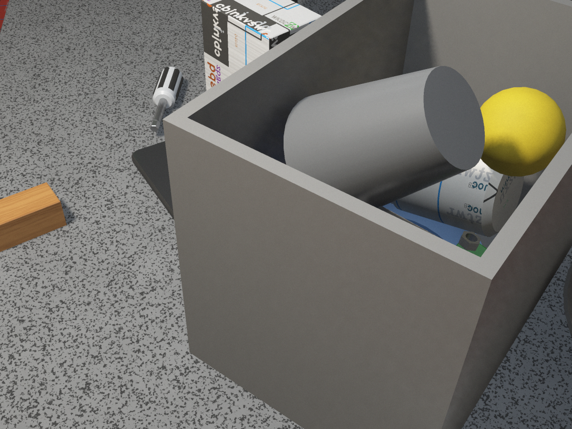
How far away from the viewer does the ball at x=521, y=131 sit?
474 millimeters
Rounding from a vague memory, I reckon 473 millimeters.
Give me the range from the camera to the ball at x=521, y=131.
474 millimeters
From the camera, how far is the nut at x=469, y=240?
478 millimeters
